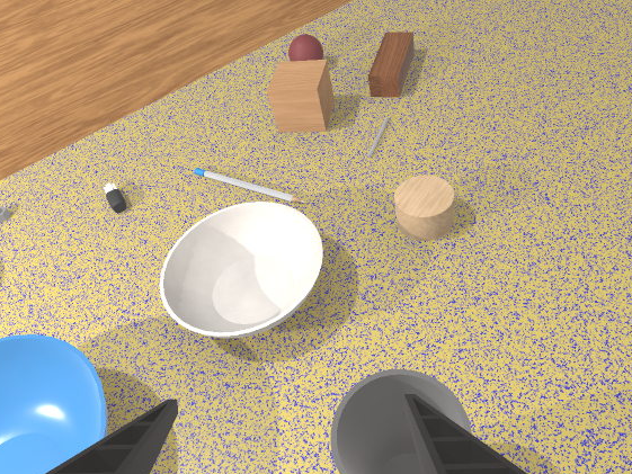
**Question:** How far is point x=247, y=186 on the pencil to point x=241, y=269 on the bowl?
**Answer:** Looks like 0.103 m.

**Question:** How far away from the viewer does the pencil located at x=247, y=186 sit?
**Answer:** Looks like 0.516 m.

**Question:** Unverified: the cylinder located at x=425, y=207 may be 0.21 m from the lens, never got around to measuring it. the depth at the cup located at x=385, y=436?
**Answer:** Around 0.305 m.

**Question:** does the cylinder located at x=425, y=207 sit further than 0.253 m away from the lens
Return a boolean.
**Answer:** true

